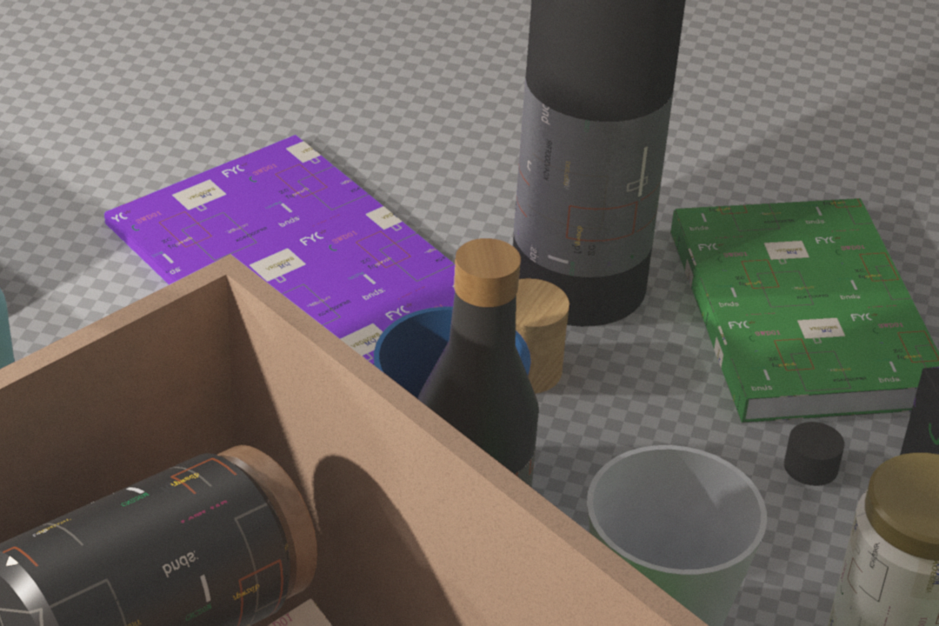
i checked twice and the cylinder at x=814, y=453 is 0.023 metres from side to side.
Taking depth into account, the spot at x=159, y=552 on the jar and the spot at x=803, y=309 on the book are 0.412 metres apart.
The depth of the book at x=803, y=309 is 0.906 metres.
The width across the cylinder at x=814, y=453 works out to 0.023 metres.
